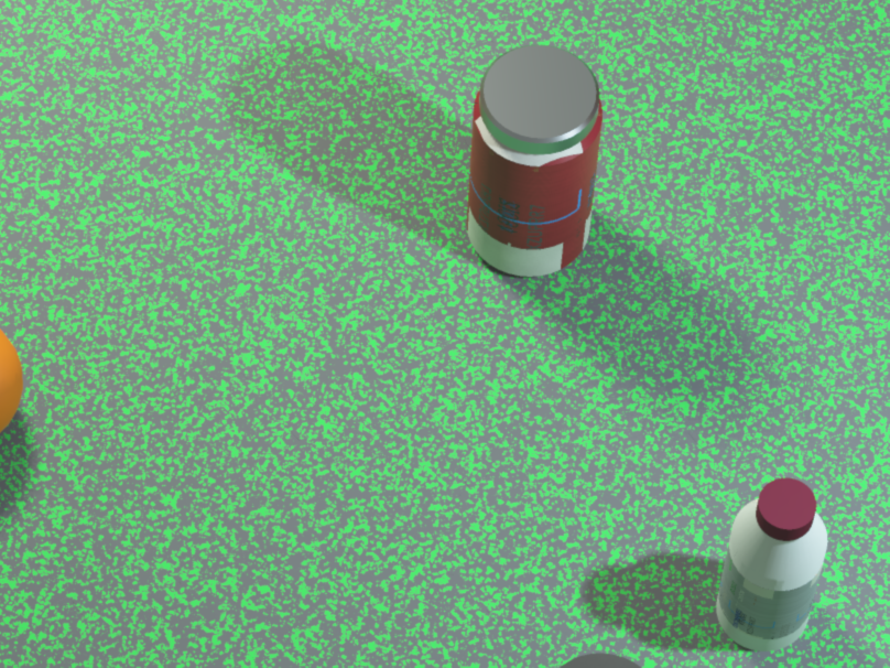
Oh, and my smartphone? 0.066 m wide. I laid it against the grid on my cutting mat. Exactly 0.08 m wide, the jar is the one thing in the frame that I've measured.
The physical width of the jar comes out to 0.08 m.
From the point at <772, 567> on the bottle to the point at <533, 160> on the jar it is 0.3 m.
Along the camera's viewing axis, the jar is 2.23 m out.
